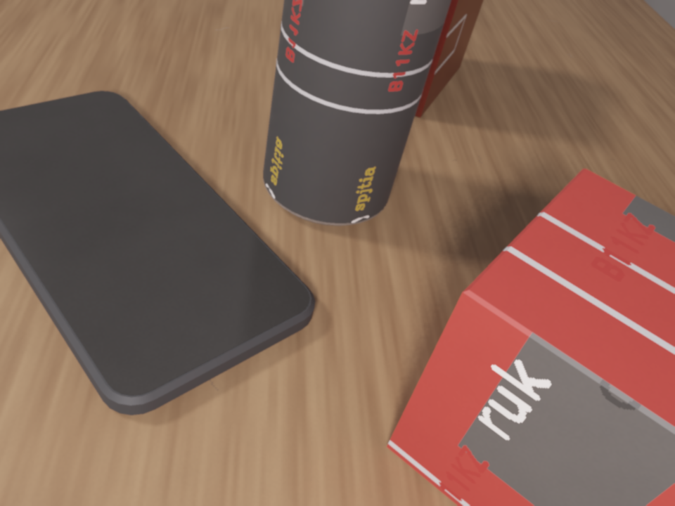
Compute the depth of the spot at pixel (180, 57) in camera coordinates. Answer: Approx. 30.6 centimetres
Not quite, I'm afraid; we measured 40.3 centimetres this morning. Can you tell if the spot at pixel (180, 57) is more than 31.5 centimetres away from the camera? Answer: Yes
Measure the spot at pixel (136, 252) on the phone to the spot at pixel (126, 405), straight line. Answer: Approx. 7.3 centimetres
